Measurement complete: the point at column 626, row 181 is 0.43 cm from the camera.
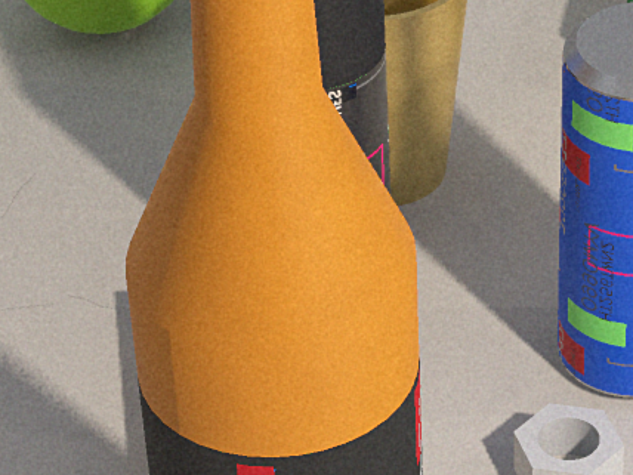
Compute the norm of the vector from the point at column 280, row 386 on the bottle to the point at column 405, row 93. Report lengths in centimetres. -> Straight line: 31.4 cm.
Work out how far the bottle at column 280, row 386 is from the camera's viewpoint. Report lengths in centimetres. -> 67.2 cm, roughly.
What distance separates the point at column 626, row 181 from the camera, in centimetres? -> Roughly 85.6 cm. The 0.43 cm figure must have the wrong number or unit.
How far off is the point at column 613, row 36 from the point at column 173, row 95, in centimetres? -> ~26.4 cm
